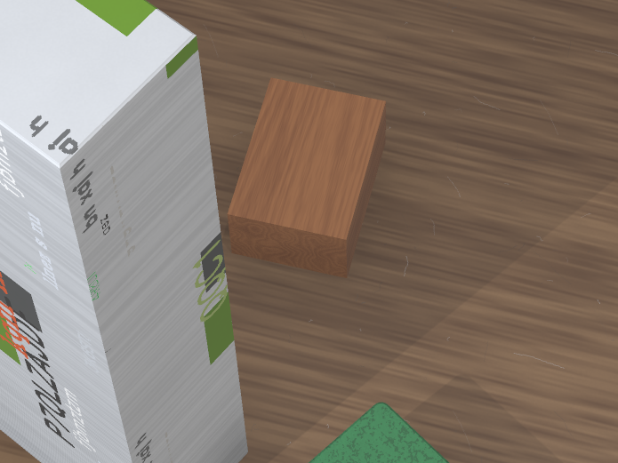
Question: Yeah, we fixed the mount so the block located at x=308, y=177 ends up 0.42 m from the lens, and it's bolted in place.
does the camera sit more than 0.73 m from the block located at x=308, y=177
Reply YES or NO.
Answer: NO

